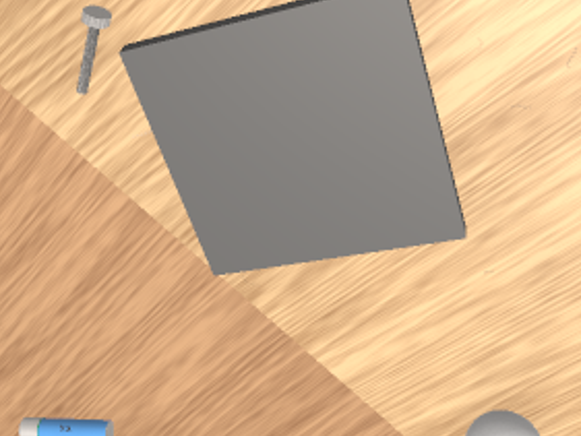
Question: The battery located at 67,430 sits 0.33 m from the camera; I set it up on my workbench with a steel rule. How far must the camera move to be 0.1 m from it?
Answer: 0.23 m

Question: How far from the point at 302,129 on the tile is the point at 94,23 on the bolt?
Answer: About 0.066 m

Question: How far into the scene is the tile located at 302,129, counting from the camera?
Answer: About 0.239 m

